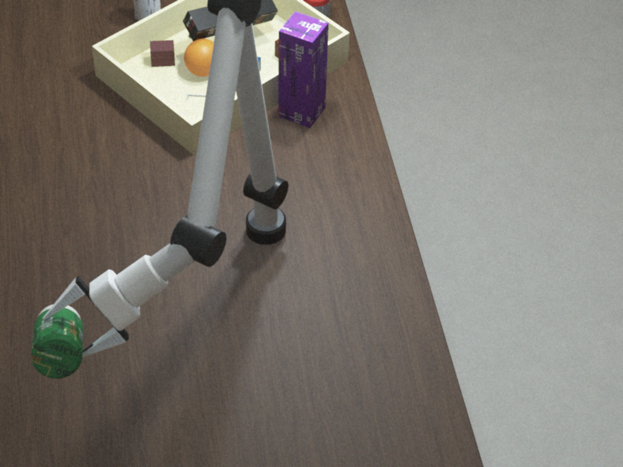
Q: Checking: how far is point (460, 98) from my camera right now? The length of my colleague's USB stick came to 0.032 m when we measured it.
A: 3.96 m
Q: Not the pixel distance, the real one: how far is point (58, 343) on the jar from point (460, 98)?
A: 2.25 m
